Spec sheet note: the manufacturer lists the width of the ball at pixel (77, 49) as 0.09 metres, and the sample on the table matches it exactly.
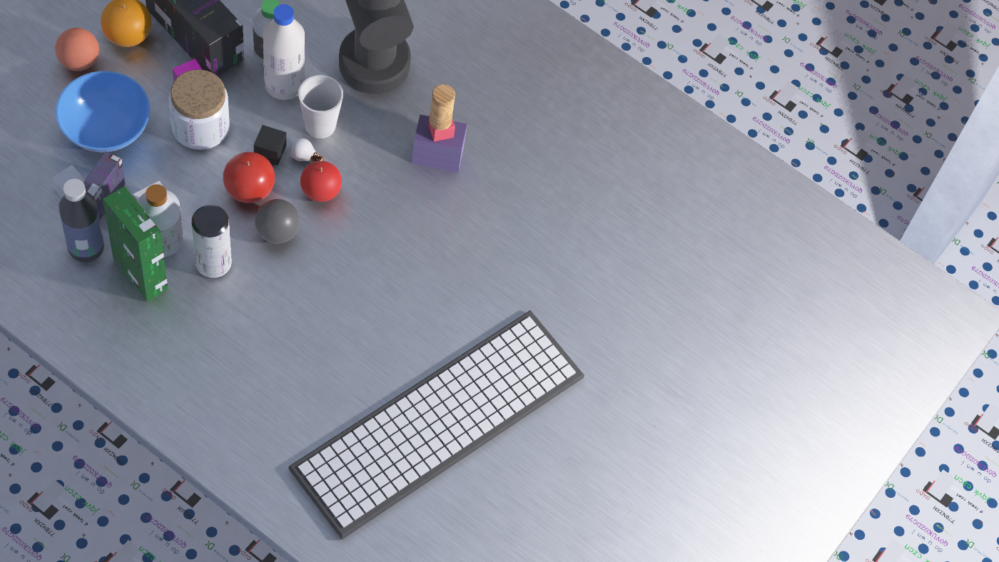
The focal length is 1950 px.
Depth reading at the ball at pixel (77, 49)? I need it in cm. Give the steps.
True span = 9.0 cm (given)
Edges: (61, 33), (92, 64)
Apparent span = √((92 - 61)² + (64 - 33)²) = 44 px
Depth = focal length · true span / apparent span = 1950 · 9.0 / 44 = 398.9 cm
